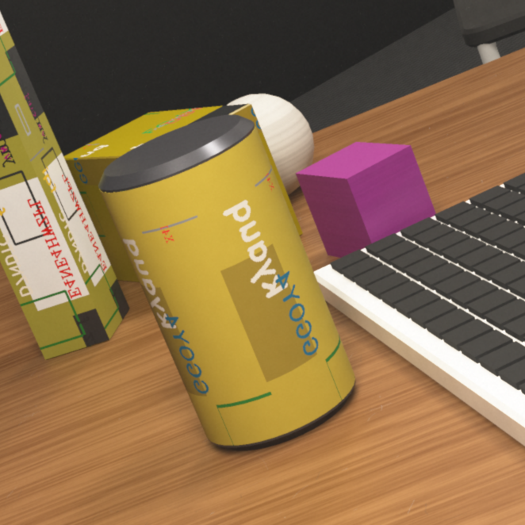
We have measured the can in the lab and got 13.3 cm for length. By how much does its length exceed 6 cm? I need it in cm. 7.3 cm
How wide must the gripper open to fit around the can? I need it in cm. about 6.5 cm
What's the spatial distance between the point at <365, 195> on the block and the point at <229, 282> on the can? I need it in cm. about 19.4 cm
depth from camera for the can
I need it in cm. about 61.7 cm
